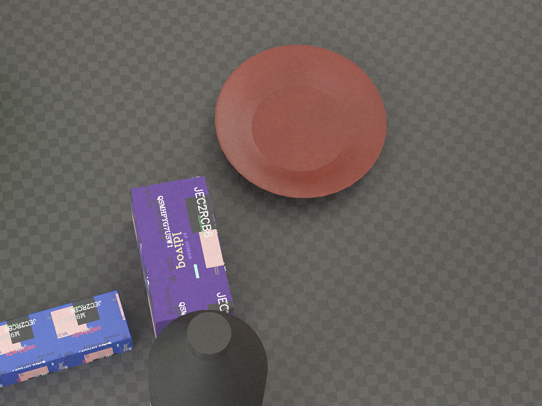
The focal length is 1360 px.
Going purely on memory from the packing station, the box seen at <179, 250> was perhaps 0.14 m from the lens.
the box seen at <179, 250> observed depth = 1.2 m
